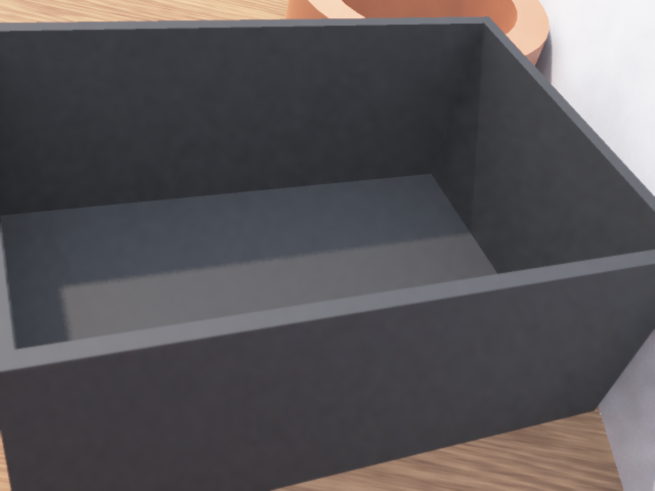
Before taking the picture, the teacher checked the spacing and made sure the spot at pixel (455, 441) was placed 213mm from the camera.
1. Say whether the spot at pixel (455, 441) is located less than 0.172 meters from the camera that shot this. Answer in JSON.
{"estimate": false}
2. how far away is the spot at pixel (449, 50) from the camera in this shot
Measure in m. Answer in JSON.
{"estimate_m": 0.256}
